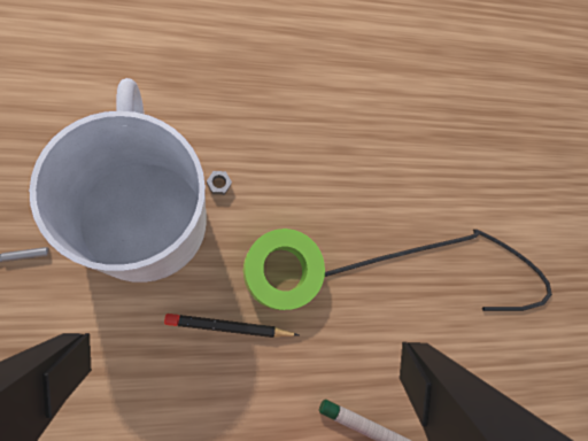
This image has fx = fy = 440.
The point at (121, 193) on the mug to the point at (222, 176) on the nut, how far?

7.3 centimeters.

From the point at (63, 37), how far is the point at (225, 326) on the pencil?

25.3 centimeters.

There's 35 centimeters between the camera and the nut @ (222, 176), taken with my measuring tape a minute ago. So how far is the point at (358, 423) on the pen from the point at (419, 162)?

22.4 centimeters.

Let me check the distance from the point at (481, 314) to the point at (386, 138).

17.3 centimeters.

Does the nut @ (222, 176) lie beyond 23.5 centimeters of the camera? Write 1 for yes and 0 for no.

1

